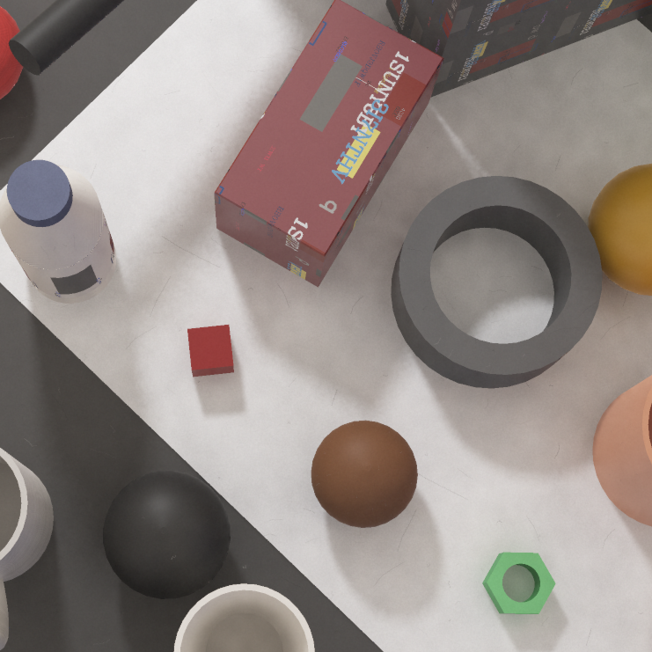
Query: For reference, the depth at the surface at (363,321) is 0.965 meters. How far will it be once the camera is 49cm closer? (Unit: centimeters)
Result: 47.5cm.
